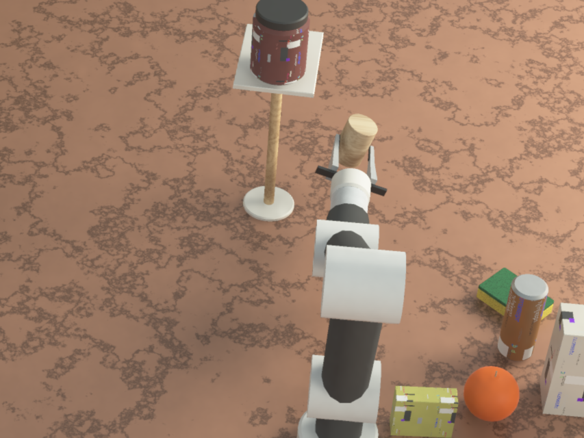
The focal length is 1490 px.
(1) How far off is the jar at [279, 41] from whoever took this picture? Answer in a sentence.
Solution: It's about 2.11 m away.
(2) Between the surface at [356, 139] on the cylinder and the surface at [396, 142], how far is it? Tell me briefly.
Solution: Just about 0.23 m.
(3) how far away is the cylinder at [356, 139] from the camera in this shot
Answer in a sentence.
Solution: That's 2.34 m.
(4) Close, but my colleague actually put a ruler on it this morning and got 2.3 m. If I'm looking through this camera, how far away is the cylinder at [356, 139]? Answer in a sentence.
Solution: The stated value is 2.3 m.
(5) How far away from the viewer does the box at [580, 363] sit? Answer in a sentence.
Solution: It's 2.01 m away.
